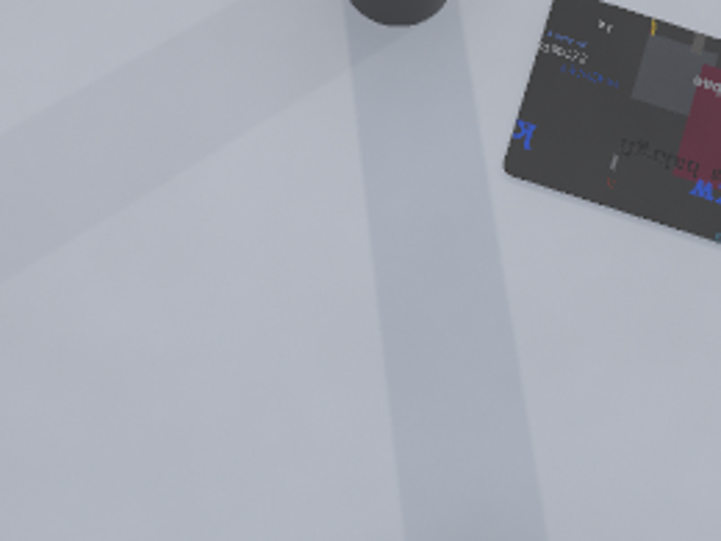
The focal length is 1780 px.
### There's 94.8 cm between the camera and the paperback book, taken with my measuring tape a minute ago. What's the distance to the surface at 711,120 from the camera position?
about 46.9 cm

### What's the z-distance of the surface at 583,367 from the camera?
about 45.5 cm

